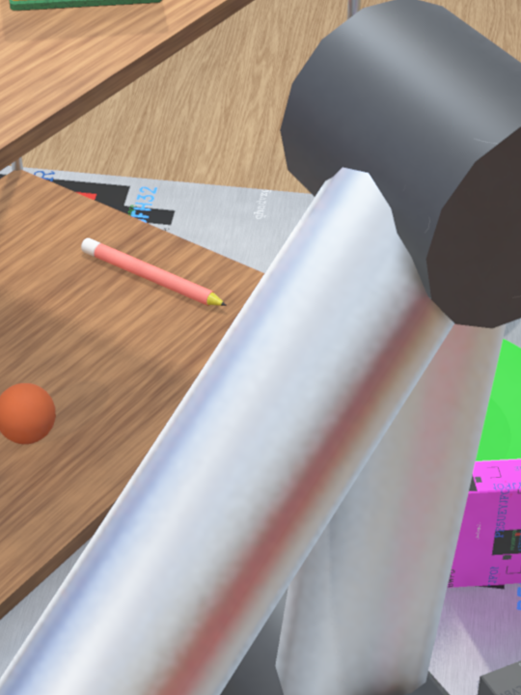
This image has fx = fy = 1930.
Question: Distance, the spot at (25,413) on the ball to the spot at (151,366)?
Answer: 12.4cm

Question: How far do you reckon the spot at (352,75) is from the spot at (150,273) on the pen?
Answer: 70.8cm

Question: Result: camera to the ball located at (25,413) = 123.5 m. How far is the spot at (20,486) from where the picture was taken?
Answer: 123cm

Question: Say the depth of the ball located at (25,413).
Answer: It looks closer to 123.5cm, so I'd double-check that 123.5 m.

